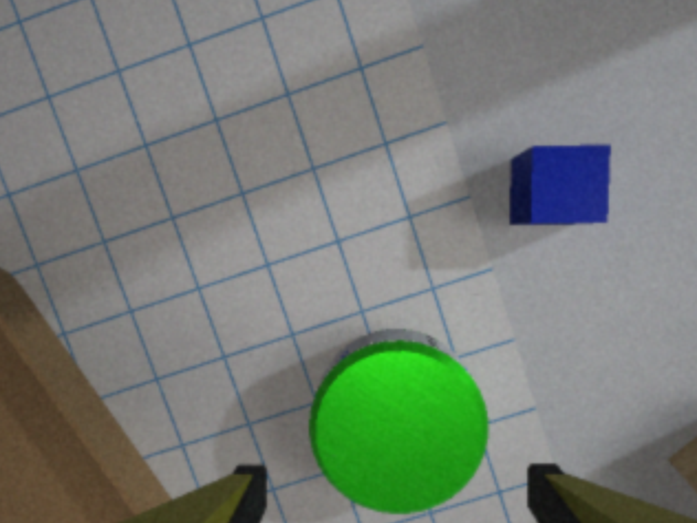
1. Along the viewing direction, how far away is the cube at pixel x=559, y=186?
19.7 centimeters.
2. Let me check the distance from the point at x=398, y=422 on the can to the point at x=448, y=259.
8.6 centimeters.
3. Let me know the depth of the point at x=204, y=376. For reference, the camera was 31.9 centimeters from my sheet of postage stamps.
24.7 centimeters.
